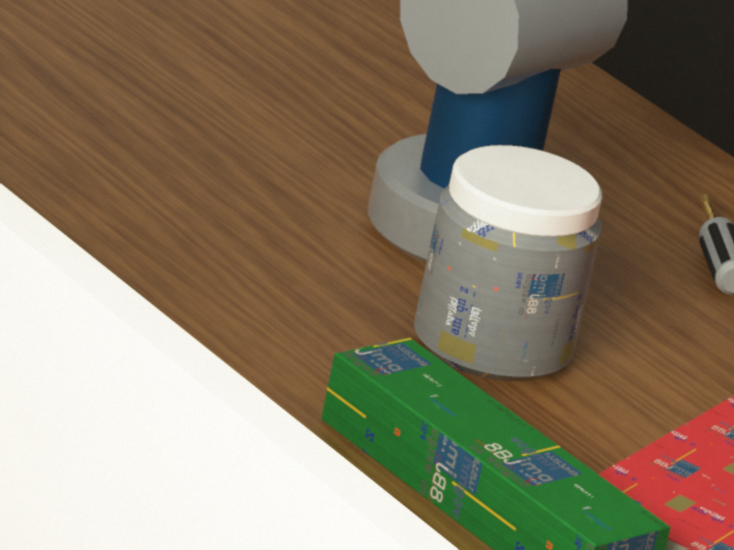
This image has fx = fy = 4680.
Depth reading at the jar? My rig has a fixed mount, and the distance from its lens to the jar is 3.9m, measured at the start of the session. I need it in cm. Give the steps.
Depth = 390.0 cm, as given
So the depth is 390.0 cm.
